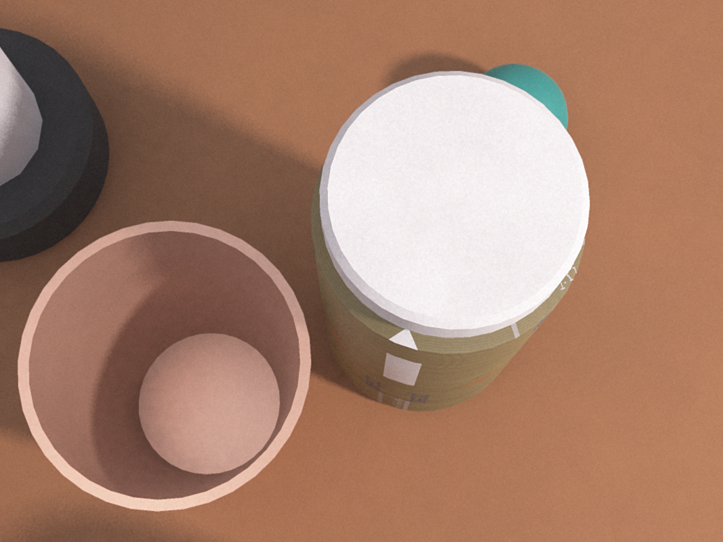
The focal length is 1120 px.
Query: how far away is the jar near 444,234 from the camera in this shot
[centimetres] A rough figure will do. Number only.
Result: 26
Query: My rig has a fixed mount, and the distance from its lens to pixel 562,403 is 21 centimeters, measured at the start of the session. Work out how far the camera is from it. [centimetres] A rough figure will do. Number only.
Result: 21
